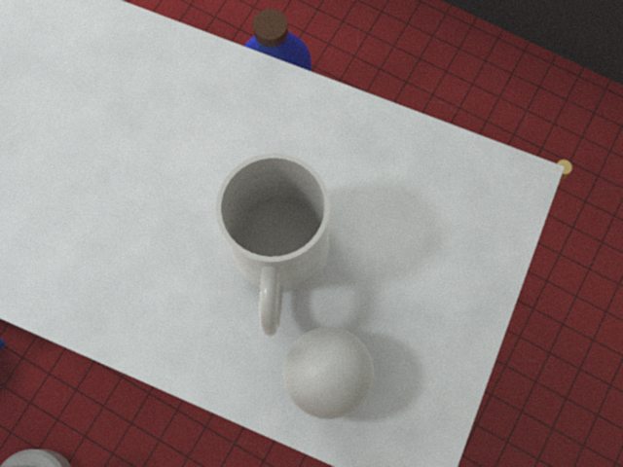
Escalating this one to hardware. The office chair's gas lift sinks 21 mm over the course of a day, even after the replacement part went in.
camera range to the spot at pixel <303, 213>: 526 mm
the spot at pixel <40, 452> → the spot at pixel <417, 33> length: 616 mm
